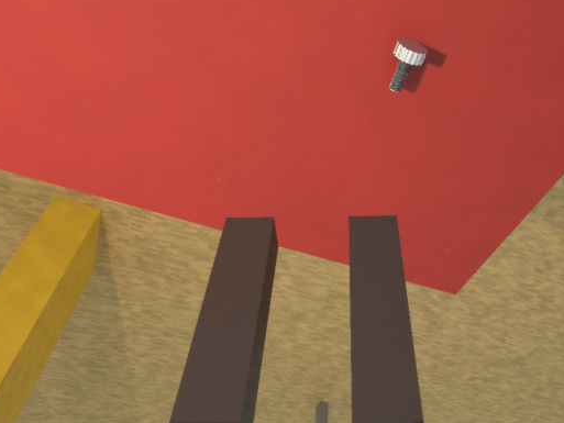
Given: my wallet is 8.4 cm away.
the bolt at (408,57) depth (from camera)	33.3 cm
